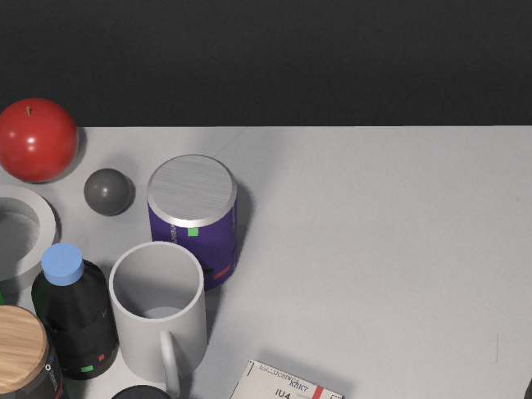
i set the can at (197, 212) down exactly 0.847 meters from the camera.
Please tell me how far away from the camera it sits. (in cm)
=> 84.7 cm
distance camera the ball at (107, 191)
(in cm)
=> 94.2 cm
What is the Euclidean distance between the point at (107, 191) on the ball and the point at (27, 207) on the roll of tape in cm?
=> 7.5 cm
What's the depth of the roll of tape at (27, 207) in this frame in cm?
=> 95.4 cm
